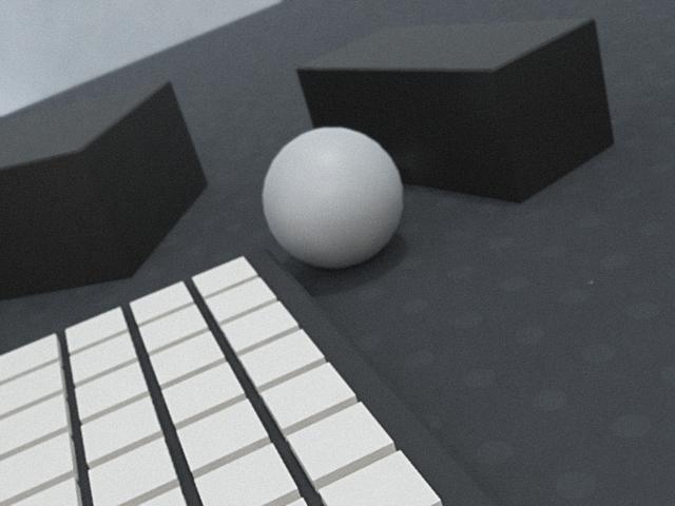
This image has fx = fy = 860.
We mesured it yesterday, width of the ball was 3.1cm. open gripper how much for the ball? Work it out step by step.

Physical size ≈ 3.1 cm (given)
No estimate is needed, so the answer is 3.1 cm.
